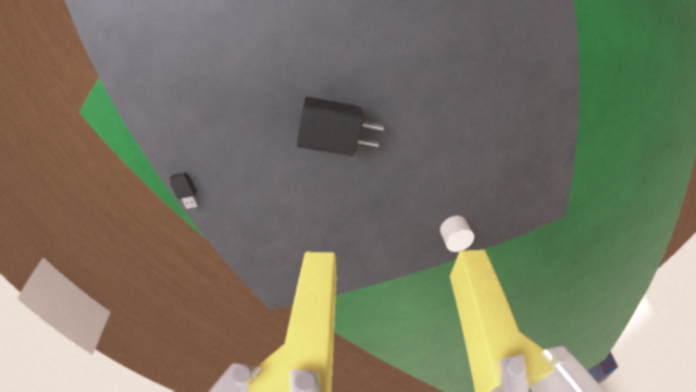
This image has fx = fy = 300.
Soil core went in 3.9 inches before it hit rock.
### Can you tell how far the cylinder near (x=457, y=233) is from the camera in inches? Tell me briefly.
About 9.9 inches.

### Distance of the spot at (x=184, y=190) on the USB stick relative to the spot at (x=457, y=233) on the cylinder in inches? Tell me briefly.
Approximately 9.4 inches.

